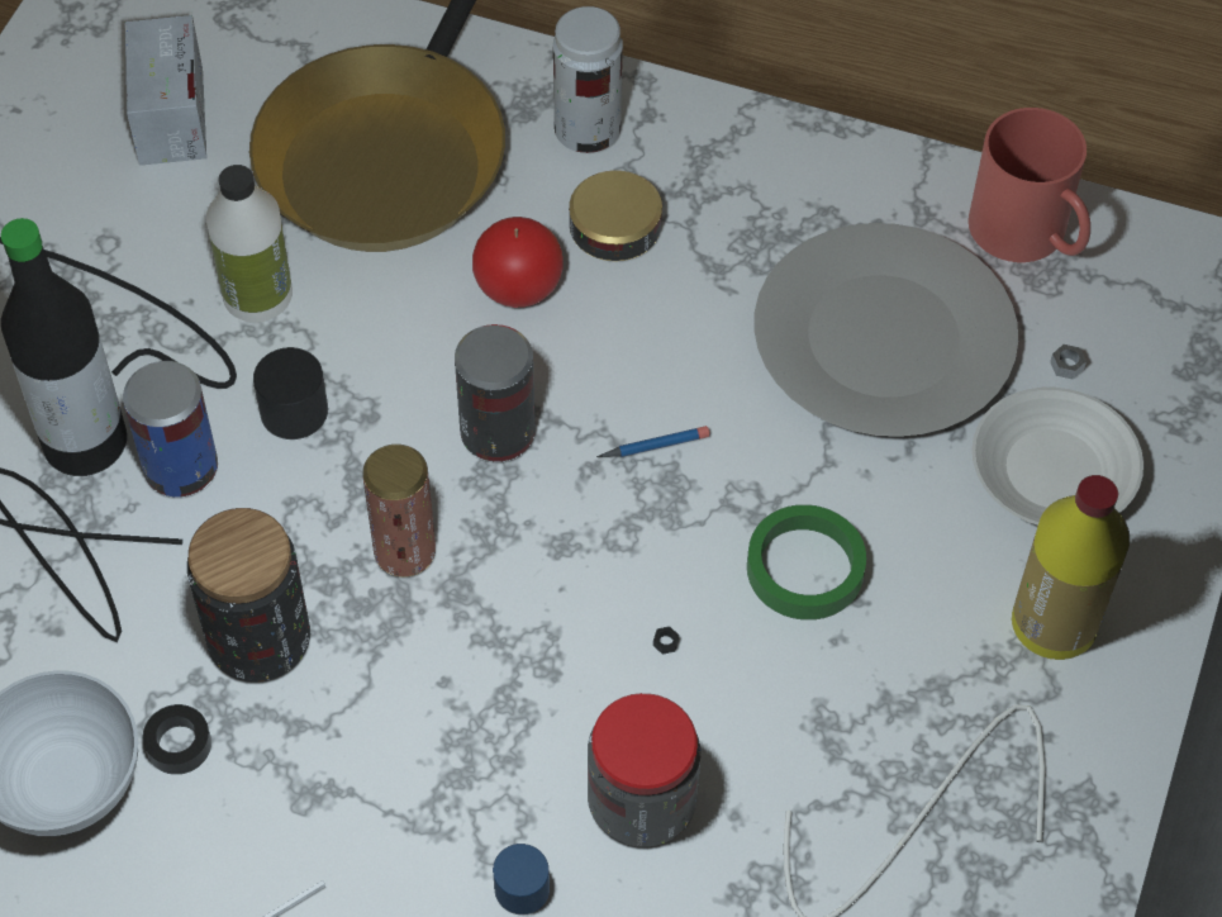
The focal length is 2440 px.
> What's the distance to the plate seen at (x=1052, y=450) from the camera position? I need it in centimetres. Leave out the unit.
209
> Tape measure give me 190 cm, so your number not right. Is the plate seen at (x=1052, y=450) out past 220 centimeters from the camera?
No.
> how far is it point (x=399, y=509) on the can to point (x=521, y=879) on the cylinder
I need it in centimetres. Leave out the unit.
28
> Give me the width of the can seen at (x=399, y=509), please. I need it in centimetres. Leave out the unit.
5
